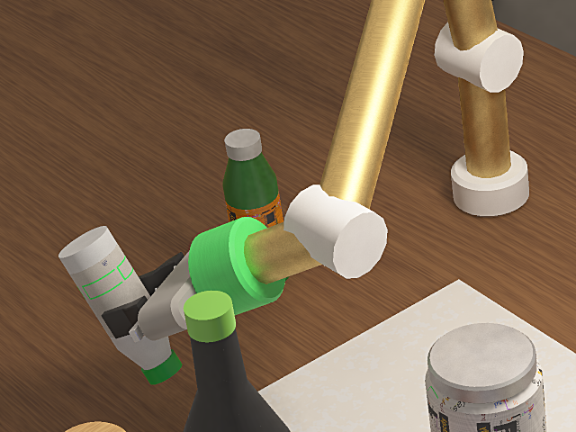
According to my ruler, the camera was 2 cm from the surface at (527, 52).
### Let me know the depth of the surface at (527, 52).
Roughly 2.05 m. The 2 cm figure must have the wrong number or unit.

